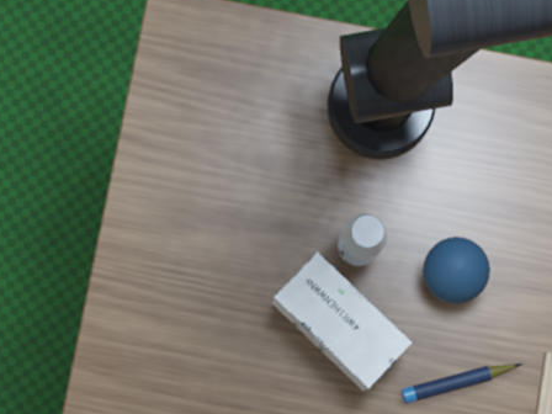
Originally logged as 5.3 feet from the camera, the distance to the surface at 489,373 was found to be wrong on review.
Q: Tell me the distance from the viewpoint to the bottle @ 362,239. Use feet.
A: 5.5 feet
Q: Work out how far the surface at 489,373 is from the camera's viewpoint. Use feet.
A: 5.9 feet
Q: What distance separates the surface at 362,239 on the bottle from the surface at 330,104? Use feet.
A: 0.6 feet
